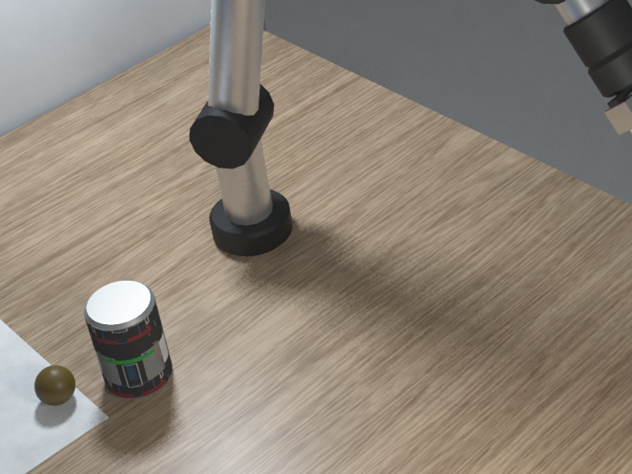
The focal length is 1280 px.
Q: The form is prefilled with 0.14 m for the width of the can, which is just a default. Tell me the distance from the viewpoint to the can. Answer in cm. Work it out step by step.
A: Actual size ~ 7.1 cm
Edges: (95, 349), (162, 330)
Size in pixels = sqrt((162 - 95)**2 + (349 - 330)**2) = 70 px
Depth = focal length * actual size / size in pixels = 1280 * 7.1 / 70 = 129.8 cm
